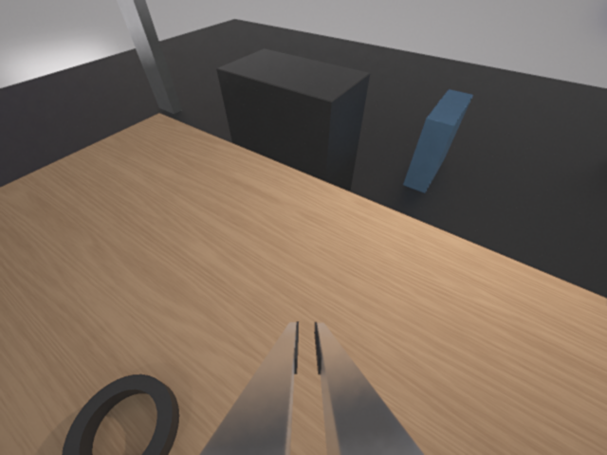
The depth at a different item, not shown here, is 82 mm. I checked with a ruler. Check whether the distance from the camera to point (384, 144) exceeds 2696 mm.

no

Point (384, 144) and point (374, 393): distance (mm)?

2460 mm or so.

